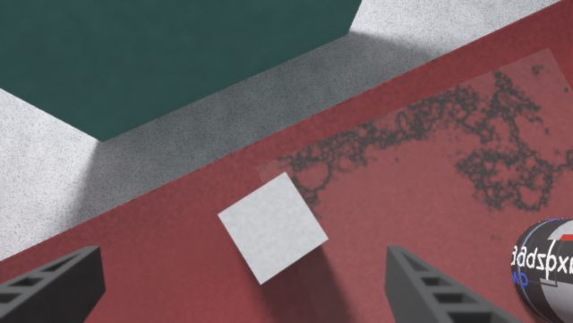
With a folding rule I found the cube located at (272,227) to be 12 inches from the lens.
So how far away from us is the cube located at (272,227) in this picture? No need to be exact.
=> 12 inches
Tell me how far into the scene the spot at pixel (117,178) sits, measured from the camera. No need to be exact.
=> 53 inches
